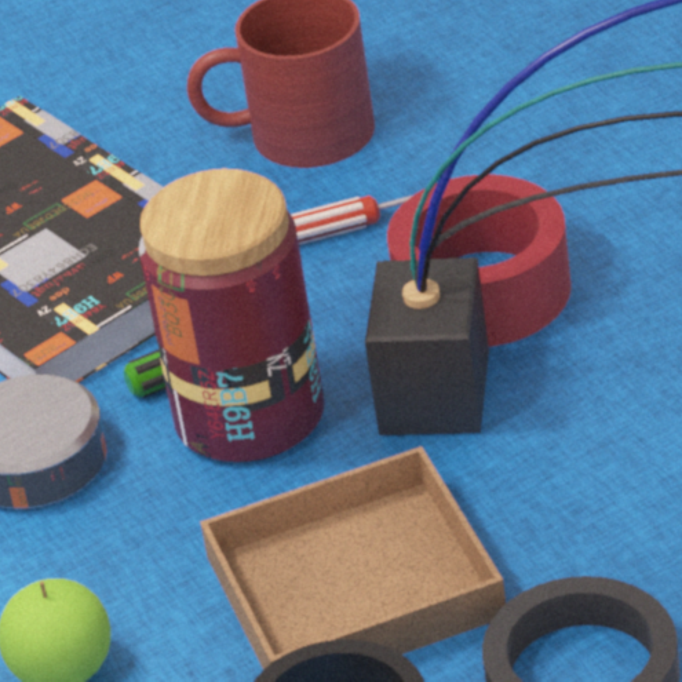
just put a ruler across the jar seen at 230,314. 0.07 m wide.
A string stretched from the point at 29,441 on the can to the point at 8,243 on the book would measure 0.16 m.
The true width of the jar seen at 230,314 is 0.07 m.
